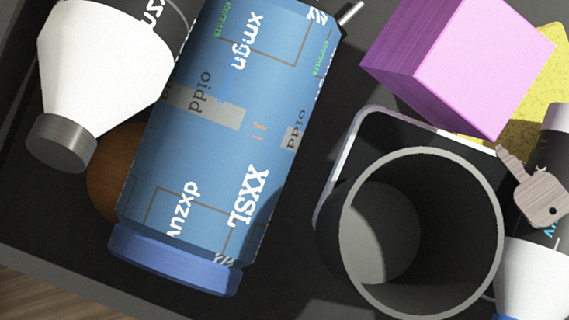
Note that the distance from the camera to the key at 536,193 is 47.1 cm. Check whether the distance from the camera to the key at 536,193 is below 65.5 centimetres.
yep
